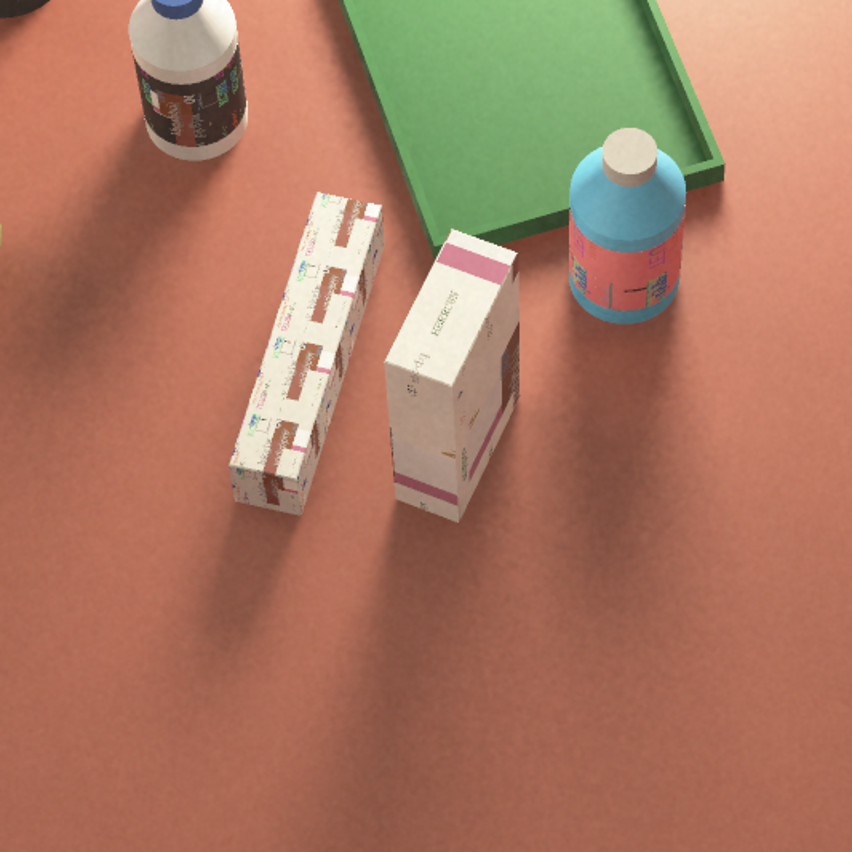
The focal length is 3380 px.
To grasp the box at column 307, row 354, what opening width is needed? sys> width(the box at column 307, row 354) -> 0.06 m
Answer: 0.06 m
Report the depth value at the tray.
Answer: 2.66 m
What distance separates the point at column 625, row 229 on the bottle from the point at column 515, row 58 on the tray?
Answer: 0.28 m
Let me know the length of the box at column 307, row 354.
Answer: 0.25 m
